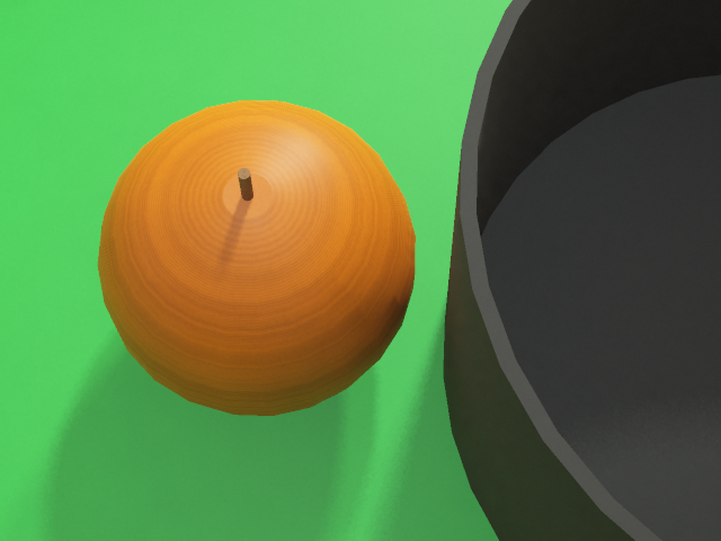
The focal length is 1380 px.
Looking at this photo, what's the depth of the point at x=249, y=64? 0.37m
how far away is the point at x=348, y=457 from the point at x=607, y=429 0.062m
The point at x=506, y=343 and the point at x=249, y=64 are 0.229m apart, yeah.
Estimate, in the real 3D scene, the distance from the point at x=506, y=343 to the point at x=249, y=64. 0.229m
